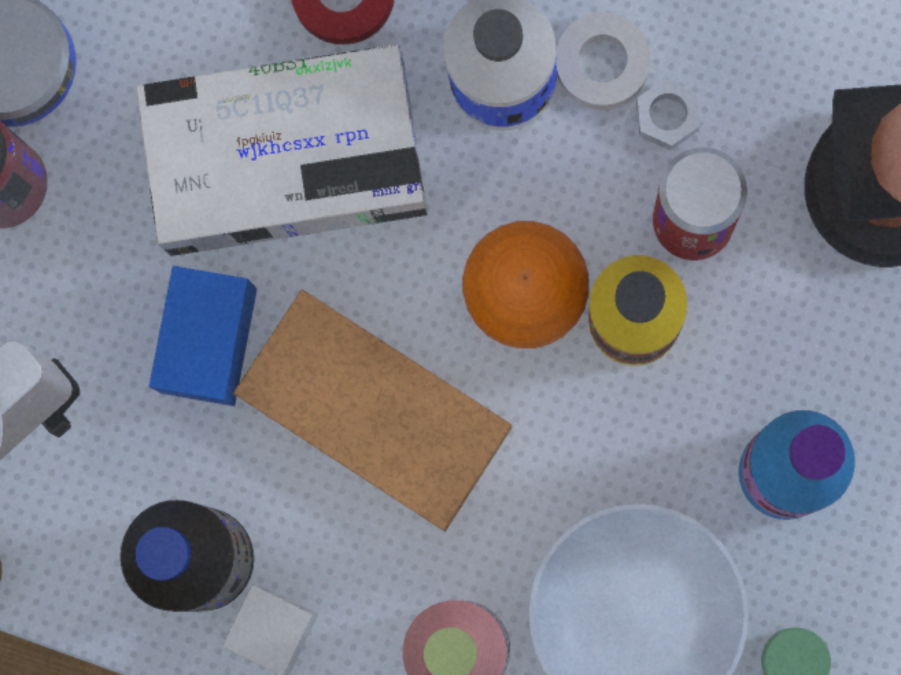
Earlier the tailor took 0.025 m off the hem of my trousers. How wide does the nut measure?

I'd put it at 0.04 m.

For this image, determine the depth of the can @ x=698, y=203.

About 1.63 m.

